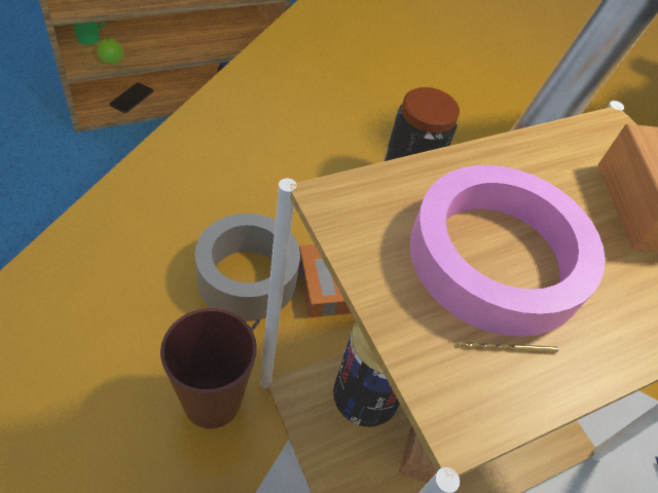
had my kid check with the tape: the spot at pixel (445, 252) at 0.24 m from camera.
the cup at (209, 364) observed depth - 0.43 m.
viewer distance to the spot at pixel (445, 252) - 0.24 m.
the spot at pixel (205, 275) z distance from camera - 0.456 m.
